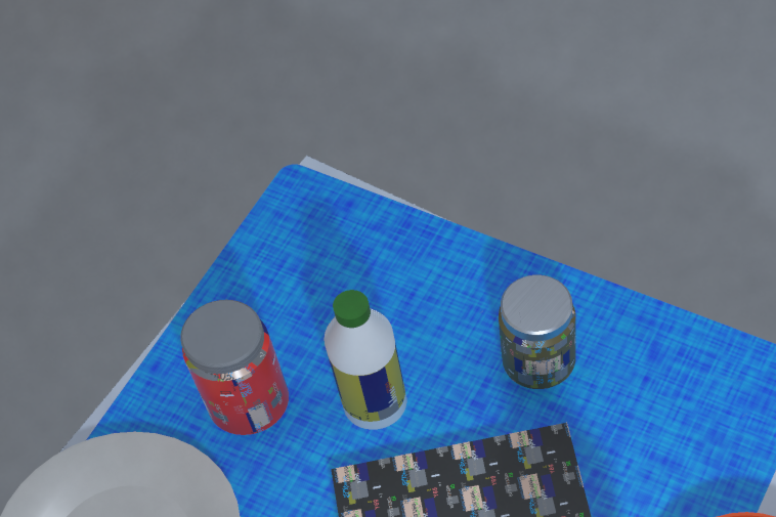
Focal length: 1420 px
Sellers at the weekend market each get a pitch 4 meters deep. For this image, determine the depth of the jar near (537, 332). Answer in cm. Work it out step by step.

True span ≈ 6.7 cm
Endpoints: (500, 333), (575, 331)
Span in pixels = sqrt((575 - 500)^2 + (333 - 331)^2) = 75 px
Depth = focal length * true span / span in pixels = 1420 * 6.7 / 75 = 126.9 cm
